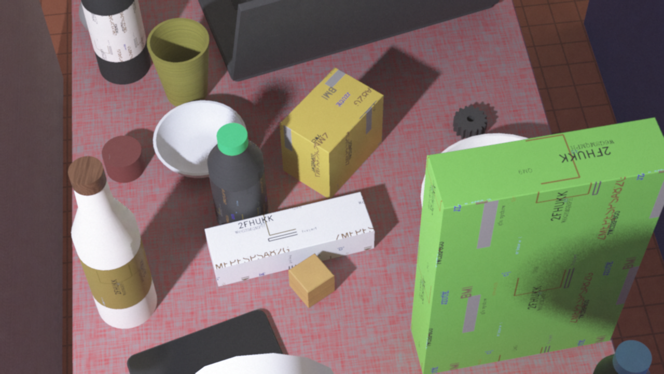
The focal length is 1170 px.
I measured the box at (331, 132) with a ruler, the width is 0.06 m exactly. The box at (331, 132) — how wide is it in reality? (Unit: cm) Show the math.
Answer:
Physical size = 6.0 cm (given)
There's nothing to calculate: the width is 6.0 cm.
